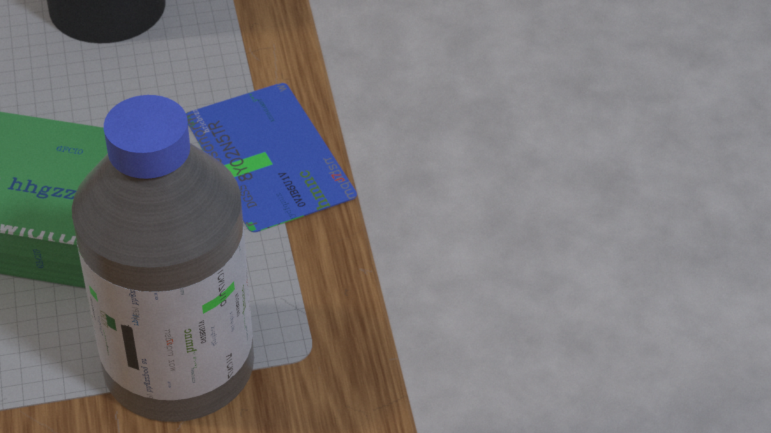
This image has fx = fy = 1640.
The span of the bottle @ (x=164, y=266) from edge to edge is 2.4 inches.
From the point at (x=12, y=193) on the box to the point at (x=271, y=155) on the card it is 4.9 inches.
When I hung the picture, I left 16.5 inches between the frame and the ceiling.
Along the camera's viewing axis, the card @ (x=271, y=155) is 30.5 inches out.
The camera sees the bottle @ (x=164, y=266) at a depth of 23.7 inches.
